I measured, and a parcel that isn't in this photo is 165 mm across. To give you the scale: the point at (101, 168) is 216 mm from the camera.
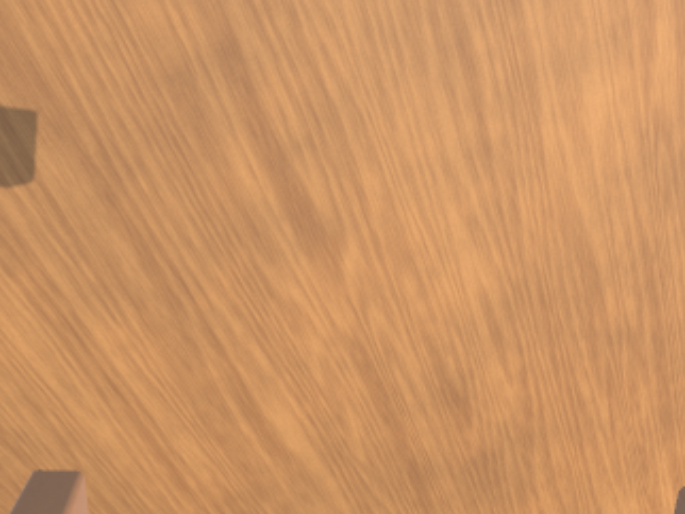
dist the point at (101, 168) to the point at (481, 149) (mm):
108
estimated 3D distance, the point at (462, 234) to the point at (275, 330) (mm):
64
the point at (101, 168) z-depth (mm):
216
